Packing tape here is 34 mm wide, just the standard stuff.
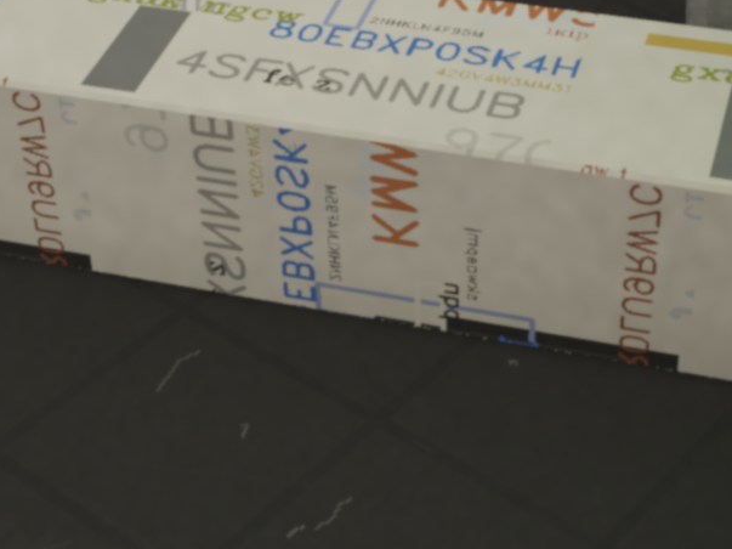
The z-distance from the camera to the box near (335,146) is 282 mm.
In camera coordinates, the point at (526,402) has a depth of 287 mm.
